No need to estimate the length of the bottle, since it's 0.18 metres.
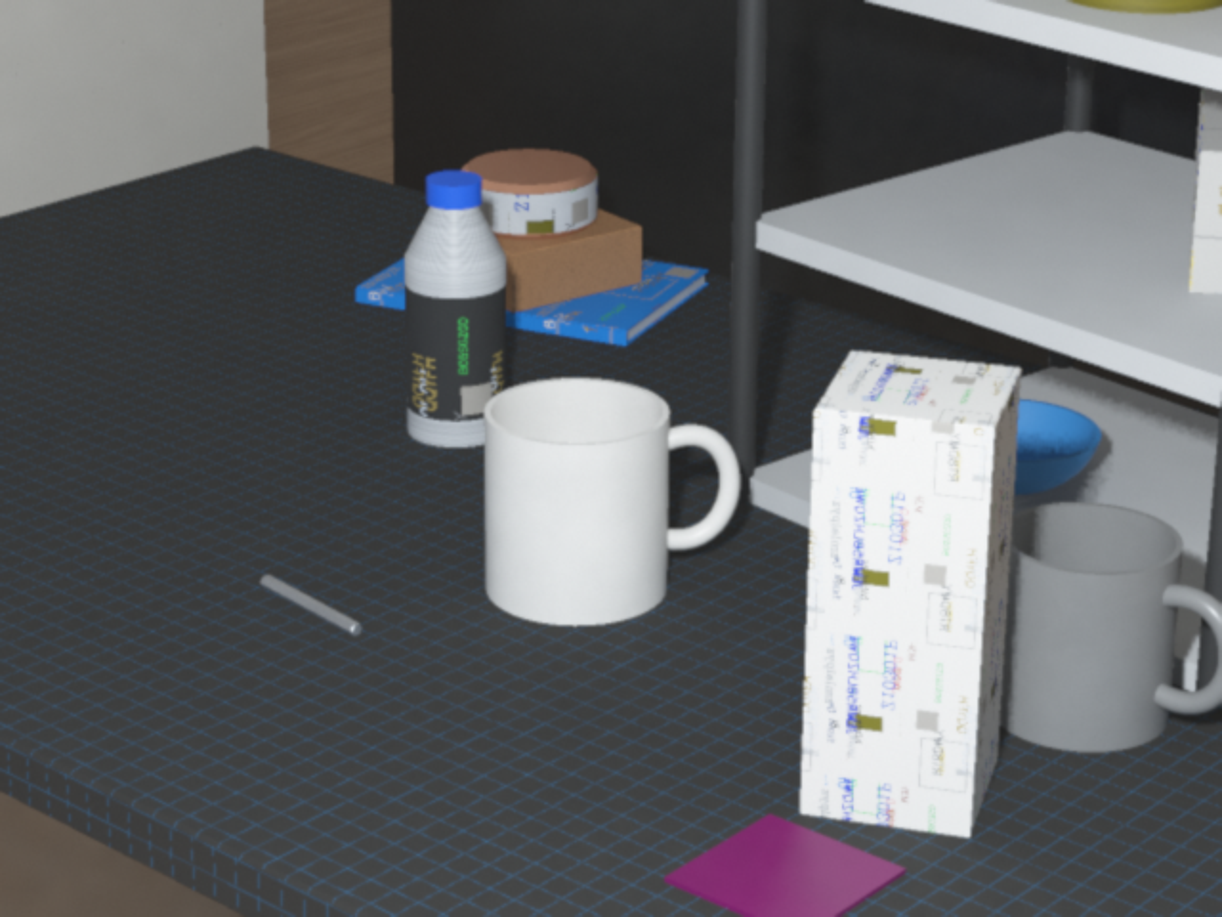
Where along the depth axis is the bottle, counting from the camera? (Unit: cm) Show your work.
Actual span = 18.0 cm (as stated)
Opposite edges: (455, 170), (455, 446)
Span in the image = 446 - 170 = 276 px
Focal length ≈ 3030 px
Distance = focal length · actual span / span in the image = 3030 · 18.0 / 276 = 197.6 cm
